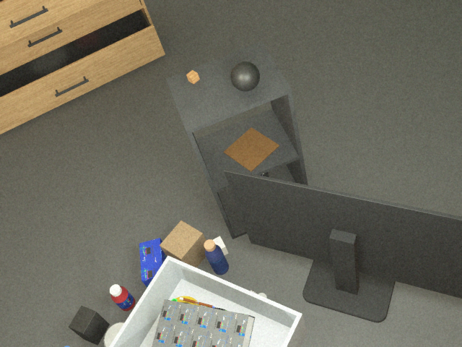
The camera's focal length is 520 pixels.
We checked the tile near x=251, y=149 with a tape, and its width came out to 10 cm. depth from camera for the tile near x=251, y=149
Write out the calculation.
True size ~ 10.0 cm (your figure)
Opposite edges: (237, 161), (265, 136)
Size in the image = sqrt((265 - 237)**2 + (161 - 136)**2) = 38 px
Distance = focal length * true size / size in the image = 520 * 10.0 / 38 = 136.8 cm
